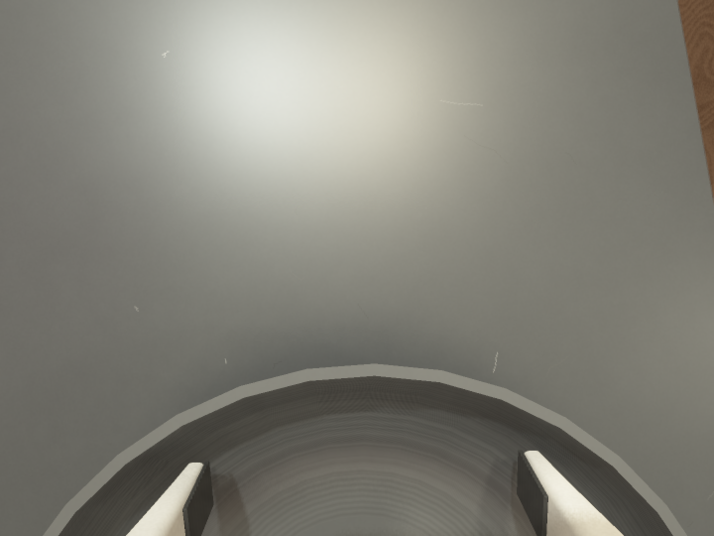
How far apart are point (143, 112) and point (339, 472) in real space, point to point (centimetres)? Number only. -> 14
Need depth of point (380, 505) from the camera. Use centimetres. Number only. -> 17.9
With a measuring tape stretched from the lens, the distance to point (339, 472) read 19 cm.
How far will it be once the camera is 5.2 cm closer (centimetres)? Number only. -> 13.8
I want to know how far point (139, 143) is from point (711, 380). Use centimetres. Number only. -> 23.3
